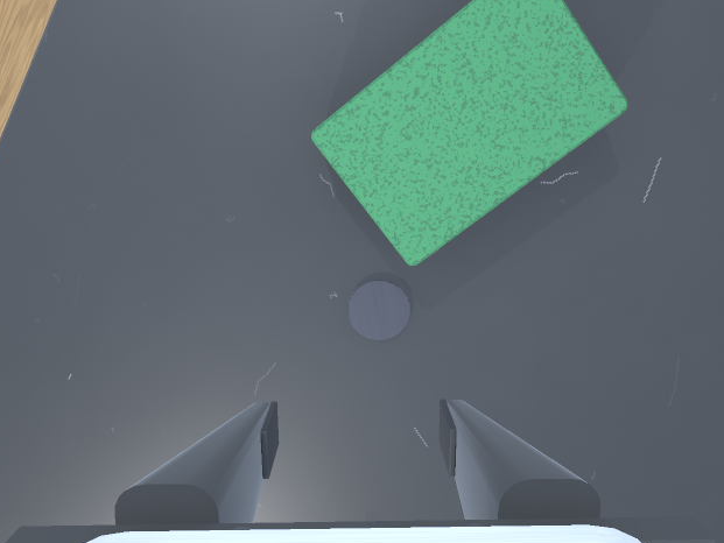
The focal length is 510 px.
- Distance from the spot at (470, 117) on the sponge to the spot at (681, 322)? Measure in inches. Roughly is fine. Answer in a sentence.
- Between the spot at (470, 117) on the sponge and the spot at (681, 322), the distance is 5 in.
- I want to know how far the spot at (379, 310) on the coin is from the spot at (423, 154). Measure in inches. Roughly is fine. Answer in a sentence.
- Going straight from the spot at (379, 310) on the coin to the spot at (423, 154) covers 3 in.
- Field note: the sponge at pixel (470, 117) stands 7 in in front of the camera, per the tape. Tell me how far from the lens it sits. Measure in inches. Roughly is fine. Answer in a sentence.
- The camera is separated from the sponge at pixel (470, 117) by 7 in.
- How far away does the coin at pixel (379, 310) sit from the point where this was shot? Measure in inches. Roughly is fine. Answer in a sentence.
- Seen from the camera, the coin at pixel (379, 310) lies at a depth of 9 in.
